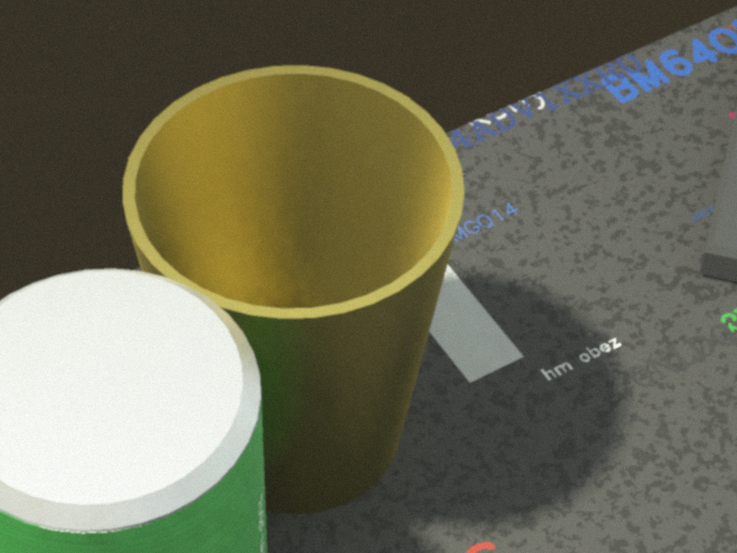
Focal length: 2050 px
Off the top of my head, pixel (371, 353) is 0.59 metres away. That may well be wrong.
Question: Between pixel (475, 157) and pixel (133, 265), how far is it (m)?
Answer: 0.278 metres

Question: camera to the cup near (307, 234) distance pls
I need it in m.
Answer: 0.573 metres

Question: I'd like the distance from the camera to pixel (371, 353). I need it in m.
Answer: 0.507 metres

